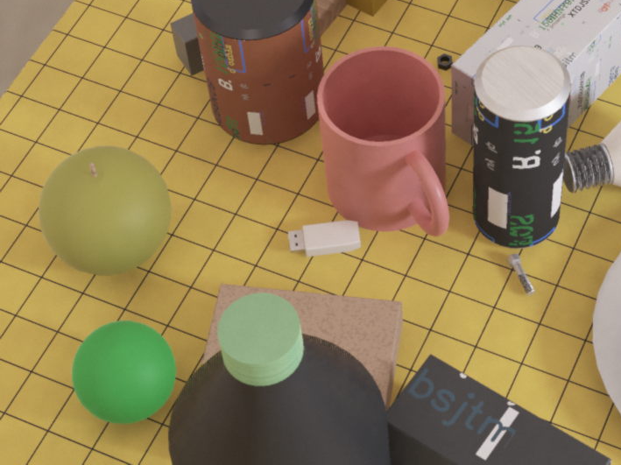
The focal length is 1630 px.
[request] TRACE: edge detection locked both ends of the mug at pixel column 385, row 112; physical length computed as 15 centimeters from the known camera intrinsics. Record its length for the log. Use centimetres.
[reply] 15 centimeters
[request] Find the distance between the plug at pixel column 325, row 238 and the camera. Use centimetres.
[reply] 131 centimeters
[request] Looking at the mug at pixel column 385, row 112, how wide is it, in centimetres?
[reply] 10 centimeters
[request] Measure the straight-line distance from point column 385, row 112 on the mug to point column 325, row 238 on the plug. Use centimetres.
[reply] 12 centimeters
